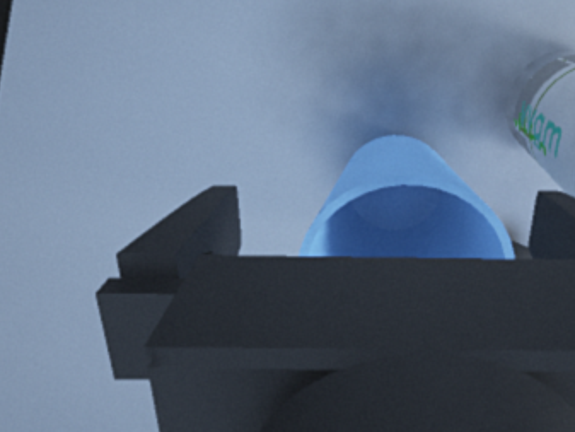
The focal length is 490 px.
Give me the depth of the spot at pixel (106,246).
Around 272 millimeters.

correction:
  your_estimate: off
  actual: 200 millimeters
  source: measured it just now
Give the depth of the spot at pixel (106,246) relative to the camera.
200 millimeters.

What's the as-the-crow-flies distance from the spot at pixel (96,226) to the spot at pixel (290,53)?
Around 99 millimeters.

